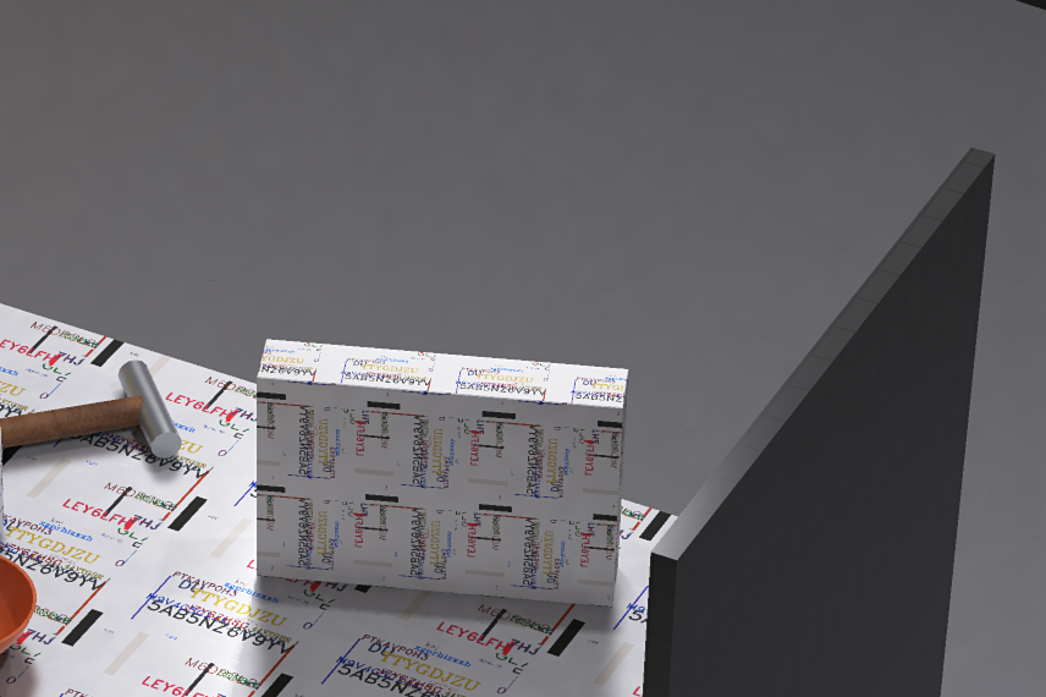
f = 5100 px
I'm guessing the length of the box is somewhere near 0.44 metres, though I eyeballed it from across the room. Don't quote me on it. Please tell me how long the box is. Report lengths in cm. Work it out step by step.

Distance ≈ 409.6 cm
Edges: (256, 457), (620, 488)
Size in the image = √((620 − 256)² + (488 − 457)²) = 365 px
True size = distance × size in the image / focal length = 409.6 × 365 / 5100 = 29.3 cm
